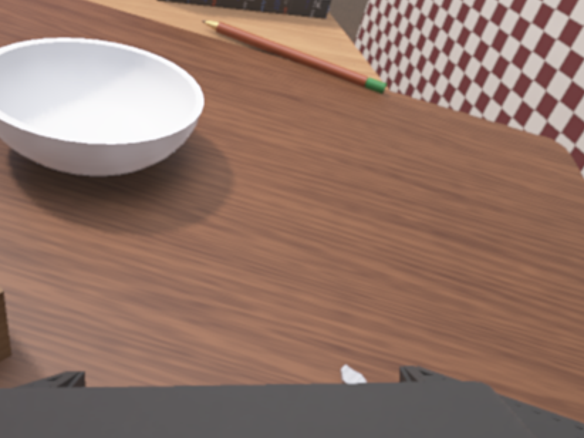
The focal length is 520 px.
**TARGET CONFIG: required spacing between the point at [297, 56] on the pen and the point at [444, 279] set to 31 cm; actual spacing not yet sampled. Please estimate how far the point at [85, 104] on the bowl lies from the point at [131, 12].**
~16.4 cm.

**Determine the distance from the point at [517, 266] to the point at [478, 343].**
~6.4 cm.

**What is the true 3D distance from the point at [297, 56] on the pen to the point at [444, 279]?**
~21.8 cm.

